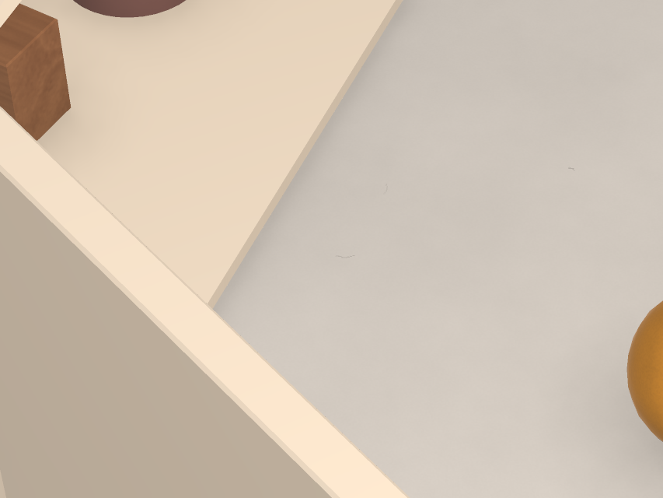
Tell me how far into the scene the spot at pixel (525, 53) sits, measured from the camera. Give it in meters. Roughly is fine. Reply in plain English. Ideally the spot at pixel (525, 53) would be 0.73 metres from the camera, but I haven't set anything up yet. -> The depth of the spot at pixel (525, 53) is 1 metre.
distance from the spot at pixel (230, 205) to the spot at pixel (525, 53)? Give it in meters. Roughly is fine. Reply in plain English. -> Taking depth into account, the spot at pixel (230, 205) and the spot at pixel (525, 53) are 0.16 metres apart.
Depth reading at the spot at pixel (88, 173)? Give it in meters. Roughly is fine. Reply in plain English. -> The camera sees the spot at pixel (88, 173) at a depth of 0.95 metres.
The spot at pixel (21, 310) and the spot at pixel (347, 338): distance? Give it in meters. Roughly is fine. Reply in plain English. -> The 3D distance between the spot at pixel (21, 310) and the spot at pixel (347, 338) comes to 0.25 metres.
